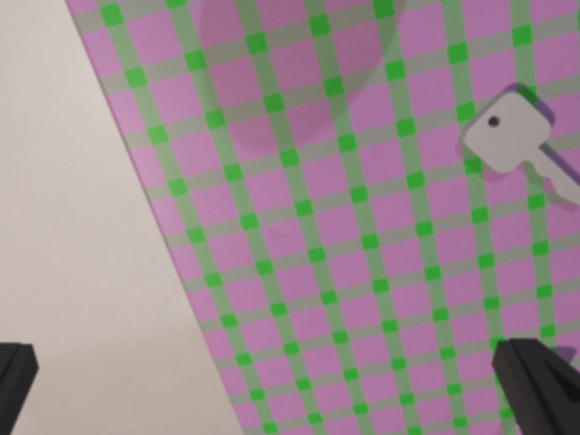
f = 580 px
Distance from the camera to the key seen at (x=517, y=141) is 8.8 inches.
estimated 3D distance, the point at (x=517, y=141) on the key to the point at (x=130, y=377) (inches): 65.5
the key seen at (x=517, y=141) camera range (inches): 8.8
